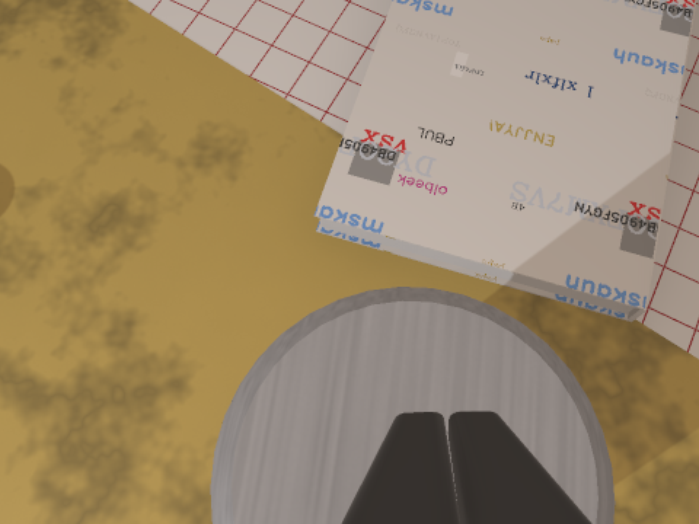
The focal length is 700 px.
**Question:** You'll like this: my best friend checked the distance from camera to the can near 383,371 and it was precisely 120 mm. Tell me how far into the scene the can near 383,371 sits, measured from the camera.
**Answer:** That's 120 mm.

